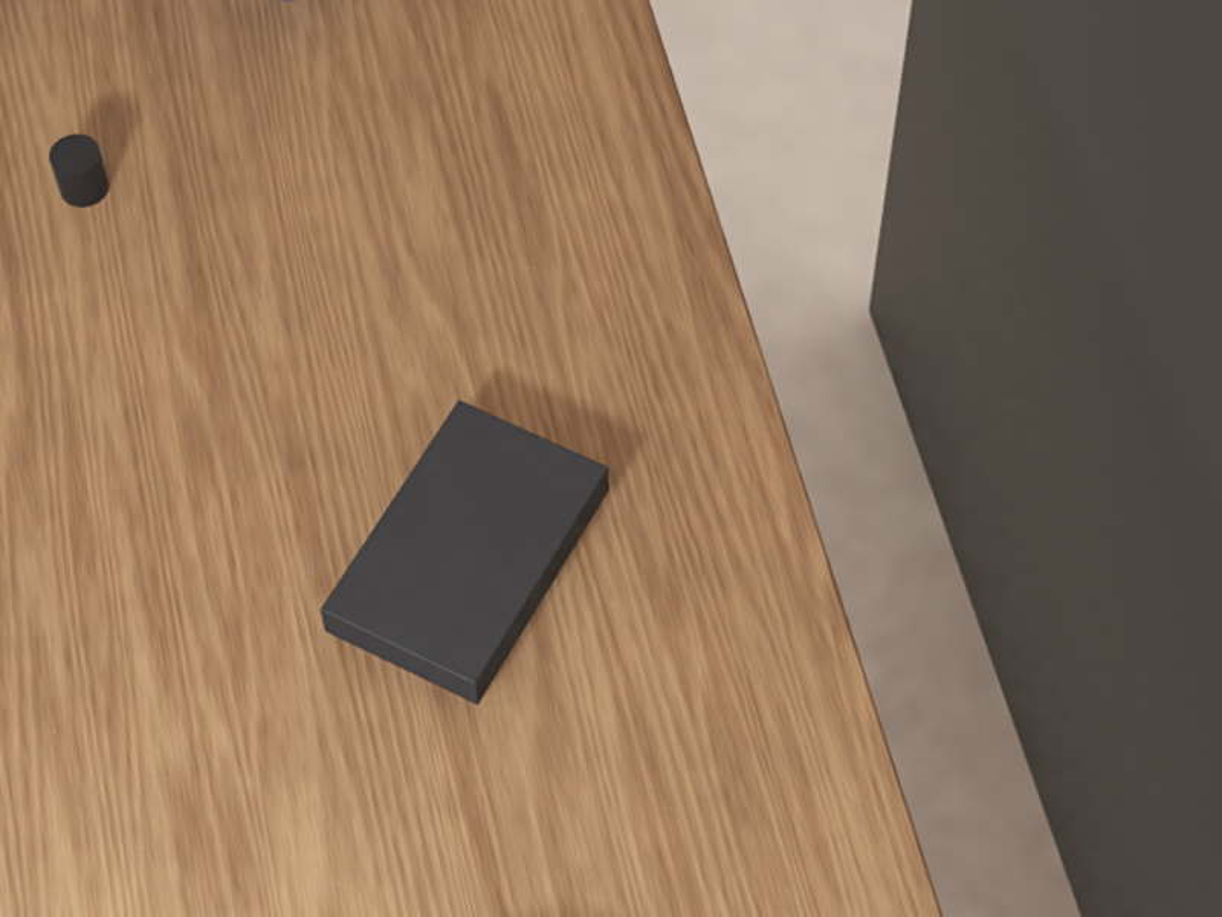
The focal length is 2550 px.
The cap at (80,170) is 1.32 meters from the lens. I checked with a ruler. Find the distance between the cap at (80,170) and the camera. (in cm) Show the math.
Distance: about 132.0 cm (given)
Answer: 132.0 cm
